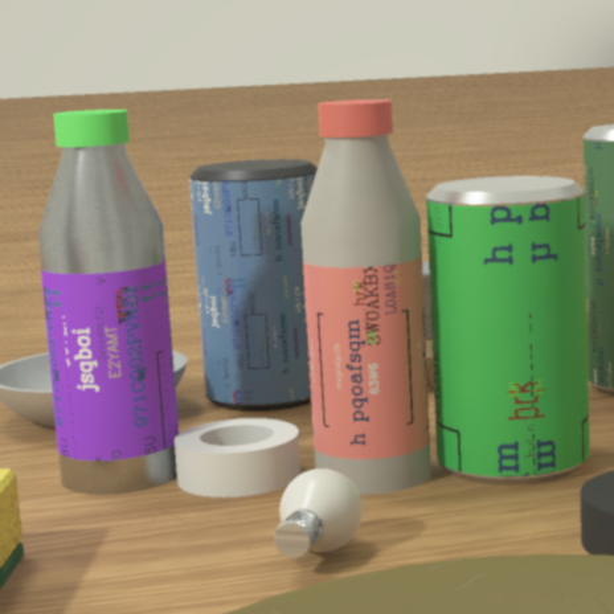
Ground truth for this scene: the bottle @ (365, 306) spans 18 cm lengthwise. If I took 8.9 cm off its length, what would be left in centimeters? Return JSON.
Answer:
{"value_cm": 9.1}
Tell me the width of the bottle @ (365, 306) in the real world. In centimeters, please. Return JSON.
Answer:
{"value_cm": 5.4}
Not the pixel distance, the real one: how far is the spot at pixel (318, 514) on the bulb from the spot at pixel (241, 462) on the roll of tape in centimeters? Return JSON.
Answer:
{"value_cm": 10.5}
